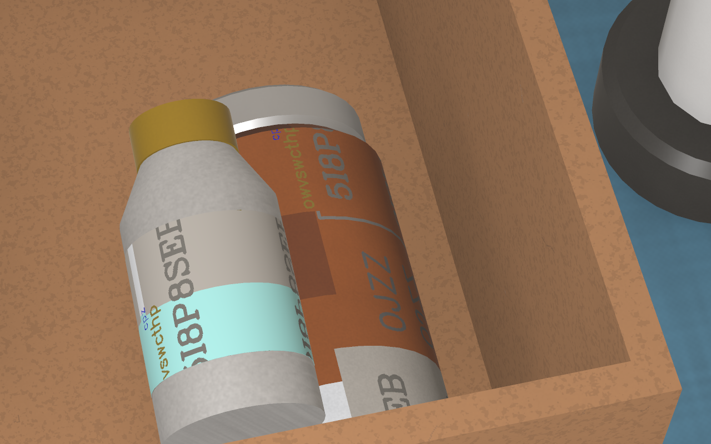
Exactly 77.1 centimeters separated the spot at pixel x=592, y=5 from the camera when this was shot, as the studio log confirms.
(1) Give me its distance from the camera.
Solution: 77.1 centimeters
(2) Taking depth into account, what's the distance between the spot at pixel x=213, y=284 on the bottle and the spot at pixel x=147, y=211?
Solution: 3.1 centimeters
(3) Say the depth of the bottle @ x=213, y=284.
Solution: 56.9 centimeters
